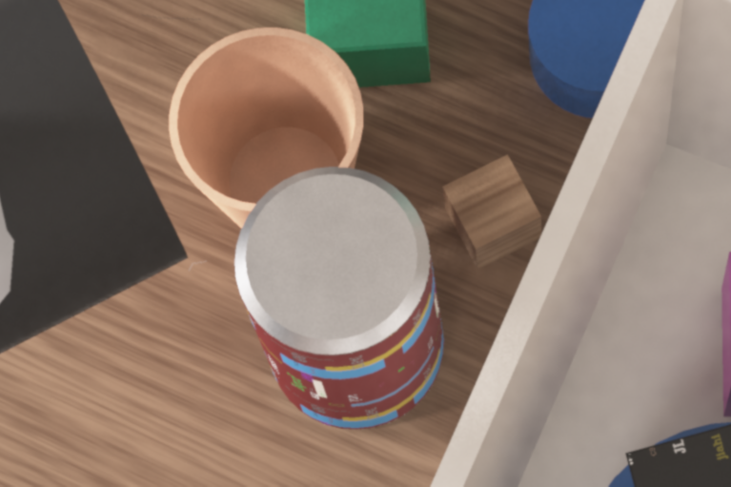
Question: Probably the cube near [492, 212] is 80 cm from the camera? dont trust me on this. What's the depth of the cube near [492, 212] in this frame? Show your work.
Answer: Actual span ≈ 3.0 cm
Edges: (457, 229), (528, 193)
Span in pixels = √((528 − 457)² + (229 − 193)²) = 80 px
Focal length ≈ 2690 px
Depth = focal length × actual span ÷ span in pixels = 2690 × 3.0 ÷ 80 = 100.9 cm
